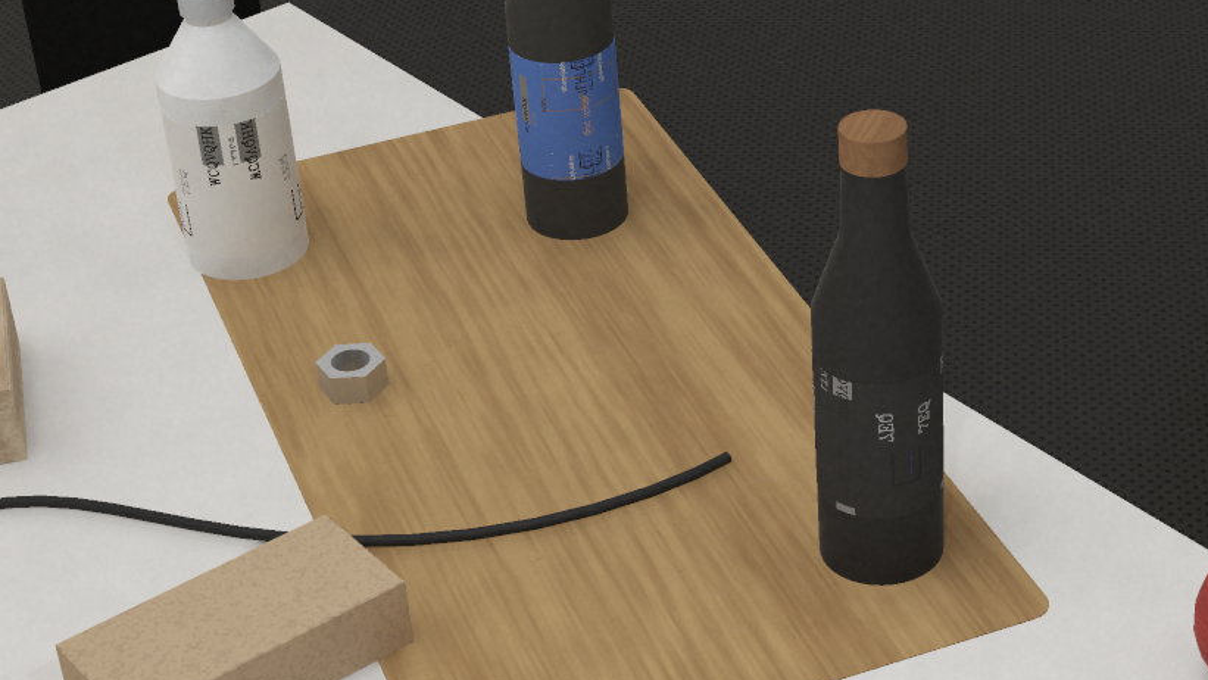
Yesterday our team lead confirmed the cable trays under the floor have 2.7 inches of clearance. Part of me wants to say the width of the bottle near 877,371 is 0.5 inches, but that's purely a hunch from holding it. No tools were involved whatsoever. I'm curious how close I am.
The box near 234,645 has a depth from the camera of 45.9 inches.
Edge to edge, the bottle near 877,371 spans 2.3 inches.
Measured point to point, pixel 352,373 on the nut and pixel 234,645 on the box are 9.6 inches apart.
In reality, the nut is 1.4 inches wide.
